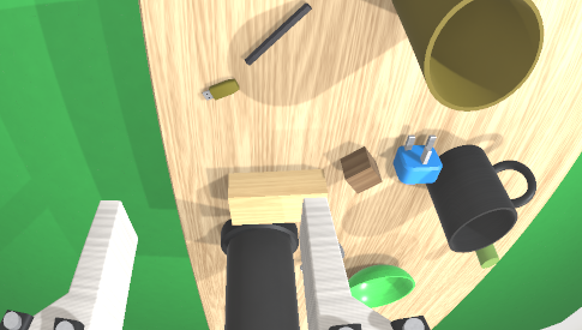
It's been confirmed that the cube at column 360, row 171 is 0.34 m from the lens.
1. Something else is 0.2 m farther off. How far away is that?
0.54 m
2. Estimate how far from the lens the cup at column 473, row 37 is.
0.23 m
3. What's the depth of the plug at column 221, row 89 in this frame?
0.286 m
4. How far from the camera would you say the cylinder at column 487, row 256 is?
0.451 m
